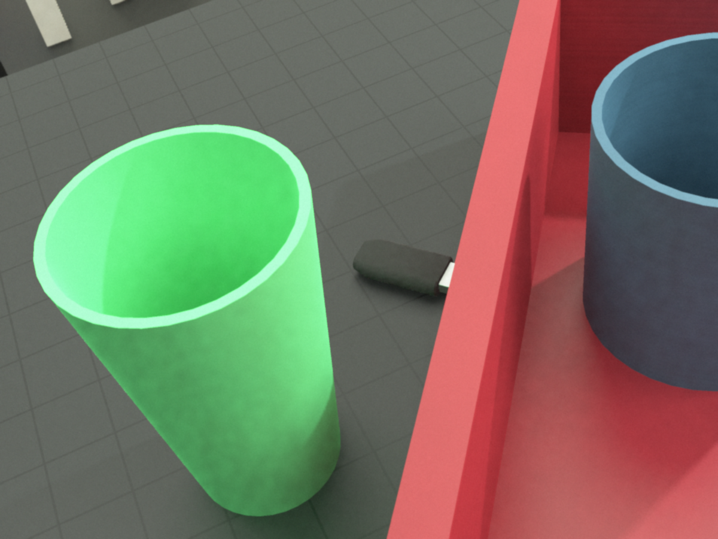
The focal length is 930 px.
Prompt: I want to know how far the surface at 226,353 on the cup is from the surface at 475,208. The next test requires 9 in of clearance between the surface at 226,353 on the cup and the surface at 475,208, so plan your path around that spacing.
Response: Roughly 3.6 in

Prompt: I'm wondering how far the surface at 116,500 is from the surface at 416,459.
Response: Roughly 5.4 in

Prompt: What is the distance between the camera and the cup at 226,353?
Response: Roughly 8.9 in

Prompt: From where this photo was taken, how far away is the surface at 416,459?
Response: Roughly 8.8 in

